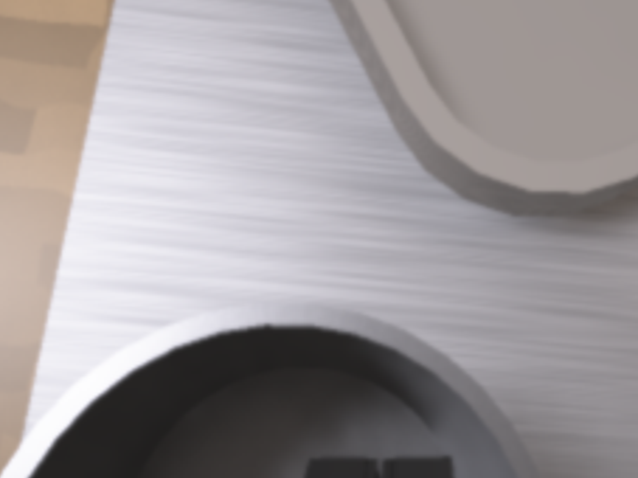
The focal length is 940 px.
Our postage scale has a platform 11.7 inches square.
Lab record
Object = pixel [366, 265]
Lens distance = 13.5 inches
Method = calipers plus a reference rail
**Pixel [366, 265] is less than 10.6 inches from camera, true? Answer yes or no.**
no

